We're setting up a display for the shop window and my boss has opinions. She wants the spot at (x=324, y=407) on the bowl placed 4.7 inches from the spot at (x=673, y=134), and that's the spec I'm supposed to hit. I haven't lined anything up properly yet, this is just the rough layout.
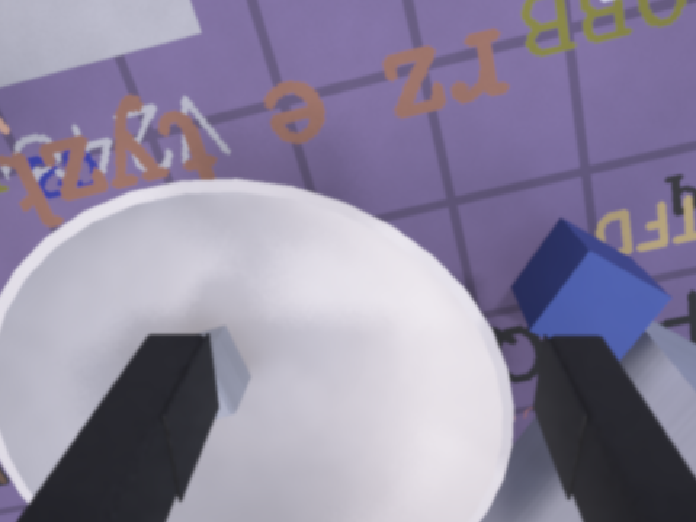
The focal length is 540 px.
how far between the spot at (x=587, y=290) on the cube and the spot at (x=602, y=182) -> About 1.5 inches.
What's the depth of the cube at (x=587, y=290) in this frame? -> About 5.8 inches.
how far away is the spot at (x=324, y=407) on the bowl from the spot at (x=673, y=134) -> About 5.8 inches.
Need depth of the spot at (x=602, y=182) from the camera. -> About 6.4 inches.
